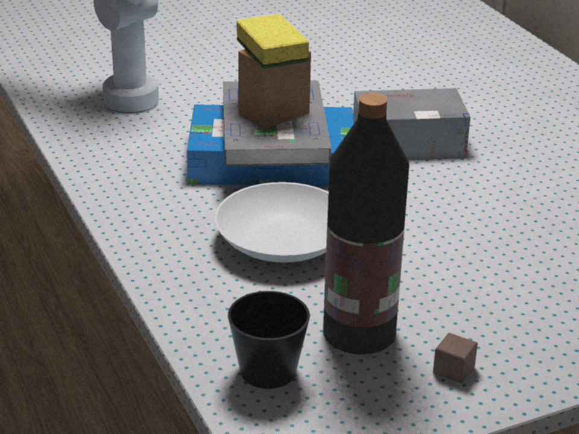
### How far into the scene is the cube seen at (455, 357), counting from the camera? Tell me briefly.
The cube seen at (455, 357) sits about 1.38 m away.

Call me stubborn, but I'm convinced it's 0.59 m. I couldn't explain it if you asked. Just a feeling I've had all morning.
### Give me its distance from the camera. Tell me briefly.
I'd estimate 1.38 m.

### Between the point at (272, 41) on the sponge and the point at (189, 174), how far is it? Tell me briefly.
It comes to 0.23 m.

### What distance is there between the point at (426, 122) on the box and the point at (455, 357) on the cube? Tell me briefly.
About 0.51 m apart.

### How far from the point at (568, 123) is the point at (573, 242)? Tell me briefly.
I get 0.35 m.

